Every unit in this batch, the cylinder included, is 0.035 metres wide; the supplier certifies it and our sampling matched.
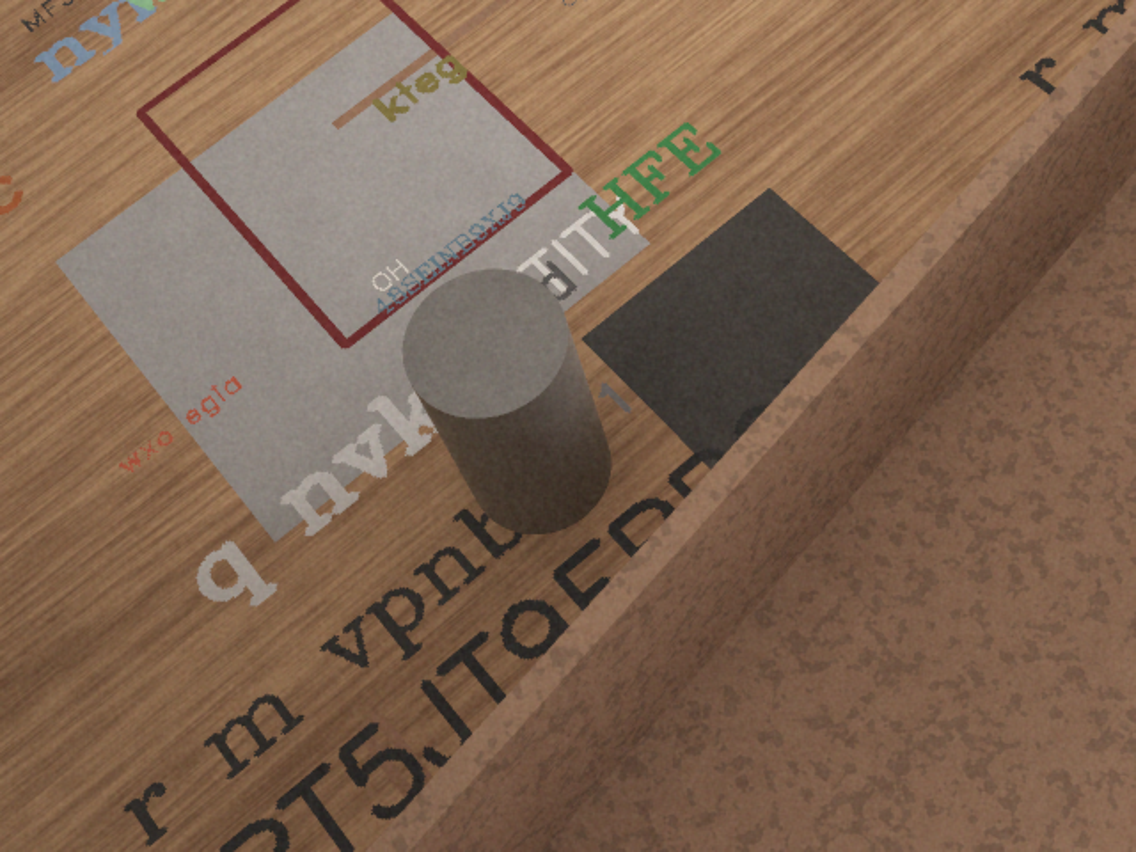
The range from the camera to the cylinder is 0.321 metres.
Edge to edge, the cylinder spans 0.035 metres.
